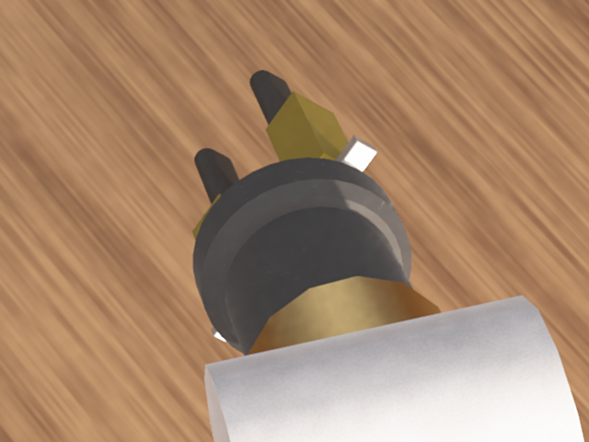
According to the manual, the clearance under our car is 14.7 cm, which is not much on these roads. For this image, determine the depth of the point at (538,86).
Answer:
144.6 cm
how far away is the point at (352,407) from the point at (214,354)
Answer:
50.2 cm
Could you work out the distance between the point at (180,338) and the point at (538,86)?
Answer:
24.6 cm
